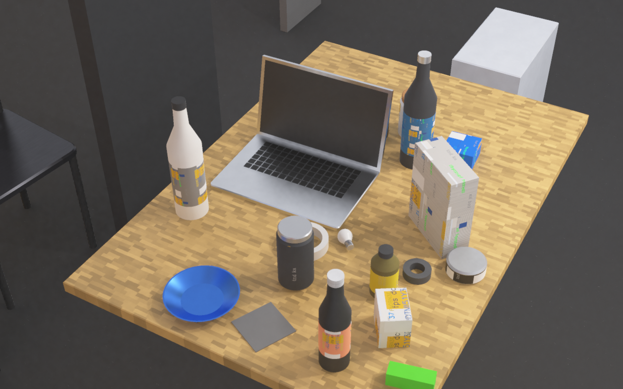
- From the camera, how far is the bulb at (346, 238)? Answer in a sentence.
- The range from the camera to the bulb at (346, 238) is 1.85 metres.
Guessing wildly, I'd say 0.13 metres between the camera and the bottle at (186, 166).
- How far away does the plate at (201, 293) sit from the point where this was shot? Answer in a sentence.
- The range from the camera to the plate at (201, 293) is 1.76 metres.
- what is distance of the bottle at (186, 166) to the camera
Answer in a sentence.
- The z-distance from the camera to the bottle at (186, 166) is 1.84 metres.
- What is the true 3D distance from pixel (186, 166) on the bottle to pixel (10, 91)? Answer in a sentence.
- A string stretched from pixel (186, 166) on the bottle to pixel (10, 91) would measure 2.5 metres.
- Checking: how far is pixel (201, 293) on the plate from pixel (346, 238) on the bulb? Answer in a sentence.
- A string stretched from pixel (201, 293) on the plate to pixel (346, 238) on the bulb would measure 0.33 metres.
